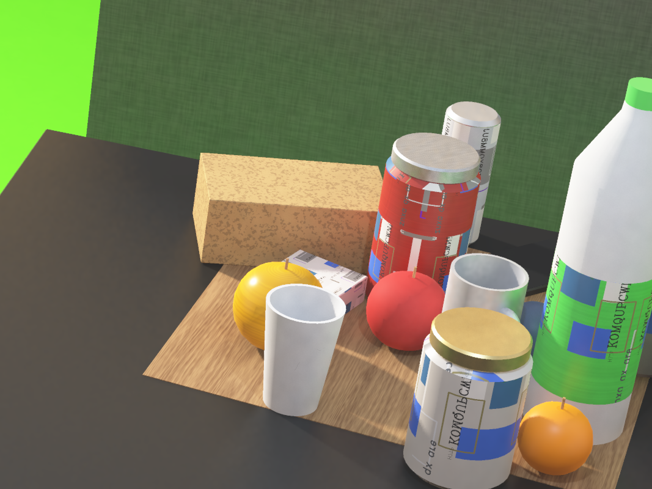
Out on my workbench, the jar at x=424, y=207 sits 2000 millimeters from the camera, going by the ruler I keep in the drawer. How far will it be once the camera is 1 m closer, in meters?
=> That would be 1 m.
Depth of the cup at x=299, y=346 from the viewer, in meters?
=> It's 1.84 m away.
